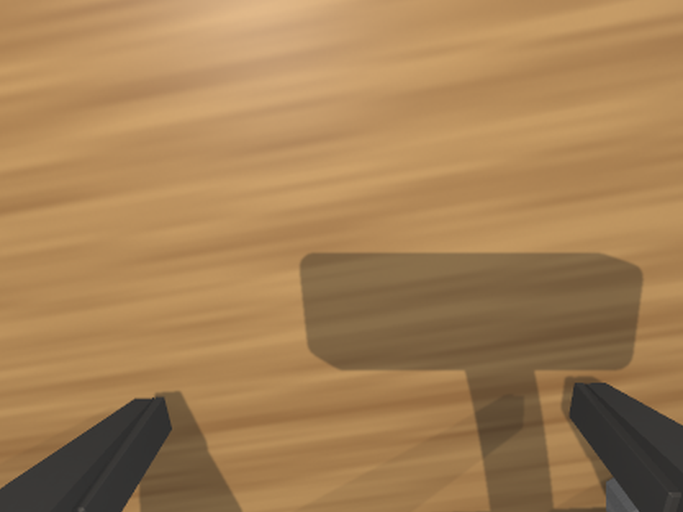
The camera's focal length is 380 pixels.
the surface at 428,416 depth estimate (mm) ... 105
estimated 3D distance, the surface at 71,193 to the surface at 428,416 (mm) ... 105
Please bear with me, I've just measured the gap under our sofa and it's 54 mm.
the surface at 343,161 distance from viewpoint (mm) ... 87
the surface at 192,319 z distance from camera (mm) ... 98
